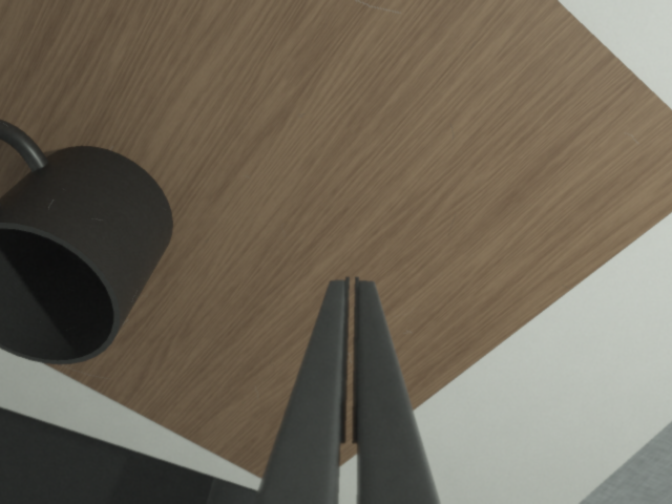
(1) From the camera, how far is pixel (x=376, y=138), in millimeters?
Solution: 320
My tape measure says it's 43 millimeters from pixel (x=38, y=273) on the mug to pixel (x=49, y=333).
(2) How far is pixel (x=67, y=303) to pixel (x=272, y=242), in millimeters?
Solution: 123
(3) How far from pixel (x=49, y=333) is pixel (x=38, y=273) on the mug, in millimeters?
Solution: 43
